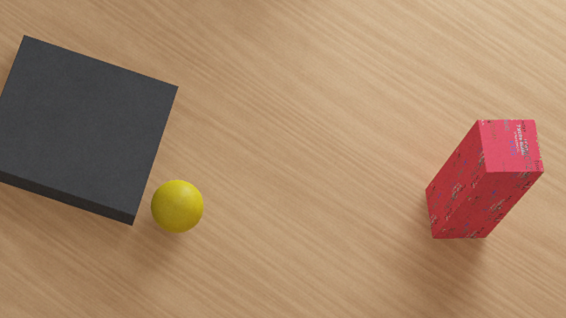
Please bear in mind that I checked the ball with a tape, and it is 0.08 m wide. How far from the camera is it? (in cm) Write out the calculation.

Actual size = 8.0 cm (from the question)
Endpoints: (151, 206), (203, 206)
Size in the image = 203 - 151 = 52 px
Focal length: about 1700 px
Depth = focal length * actual size / size in the image = 1700 * 8.0 / 52 = 261.5 cm
